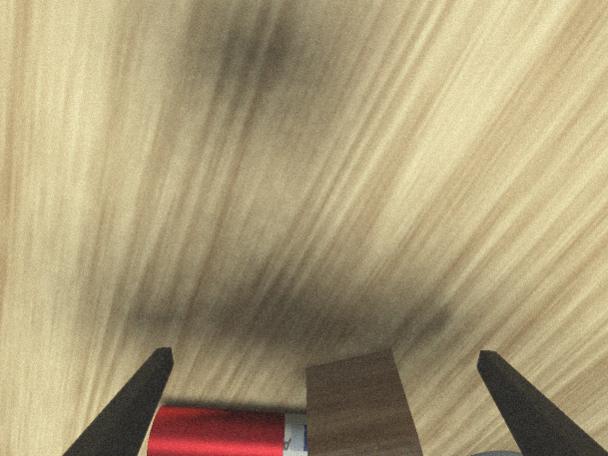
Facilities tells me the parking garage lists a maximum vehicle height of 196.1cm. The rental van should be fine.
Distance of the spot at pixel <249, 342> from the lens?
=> approx. 13.6cm
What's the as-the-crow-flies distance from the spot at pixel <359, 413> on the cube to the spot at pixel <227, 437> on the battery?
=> approx. 6cm
